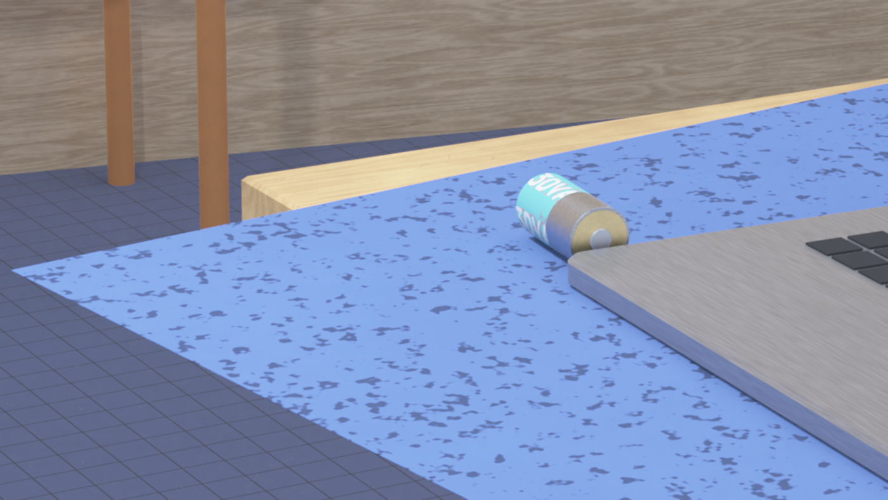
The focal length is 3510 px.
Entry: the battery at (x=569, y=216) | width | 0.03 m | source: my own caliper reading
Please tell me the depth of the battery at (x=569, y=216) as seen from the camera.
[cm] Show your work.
True span = 3.0 cm (given)
Edge pixels: (554, 249), (589, 193)
Span in pixels = √((589 − 554)² + (249 − 193)²) = 66 px
Distance from the camera = focal length × true span / span in pixels = 3510 × 3.0 / 66 = 159.5 cm
